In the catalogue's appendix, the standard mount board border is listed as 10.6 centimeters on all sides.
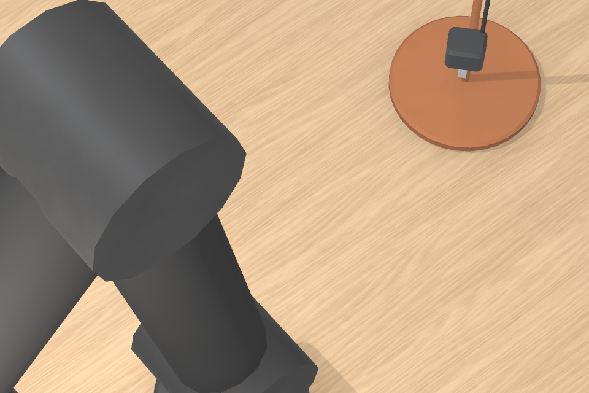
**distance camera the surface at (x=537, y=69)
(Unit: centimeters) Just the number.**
151.4

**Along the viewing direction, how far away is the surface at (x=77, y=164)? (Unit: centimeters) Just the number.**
78.6

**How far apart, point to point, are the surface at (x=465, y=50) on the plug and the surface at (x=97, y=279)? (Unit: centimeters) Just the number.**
49.9

